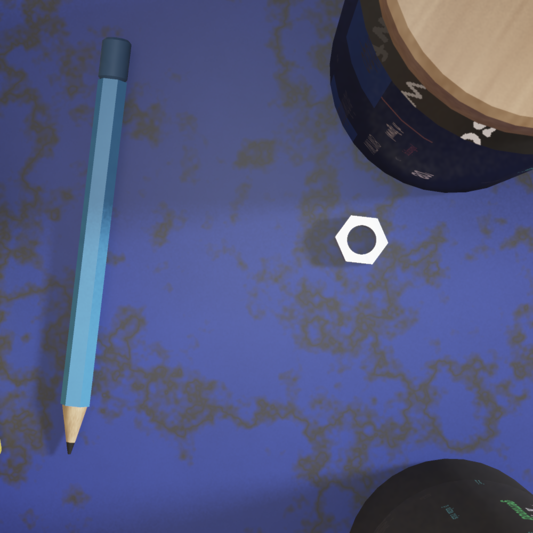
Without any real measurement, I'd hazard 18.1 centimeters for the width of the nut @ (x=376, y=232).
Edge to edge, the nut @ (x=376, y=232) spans 1.9 centimeters.
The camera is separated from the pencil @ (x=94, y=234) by 37.3 centimeters.
